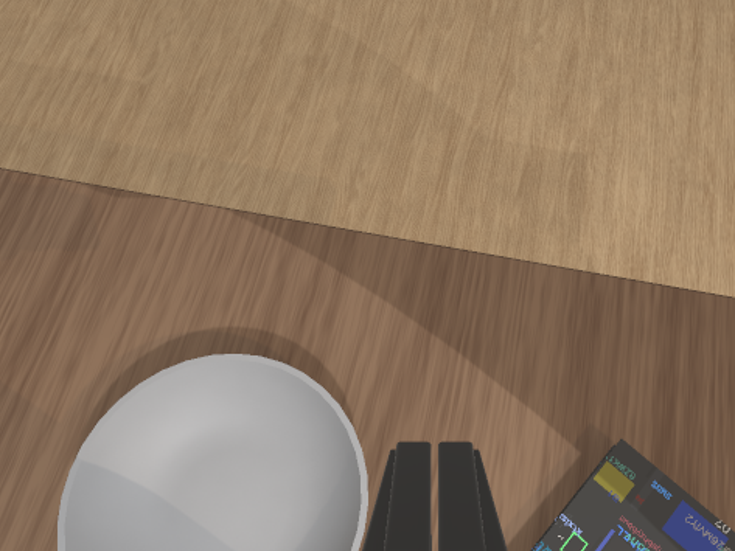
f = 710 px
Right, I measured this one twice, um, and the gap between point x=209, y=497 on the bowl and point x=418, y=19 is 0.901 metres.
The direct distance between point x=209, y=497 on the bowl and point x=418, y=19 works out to 0.901 metres.
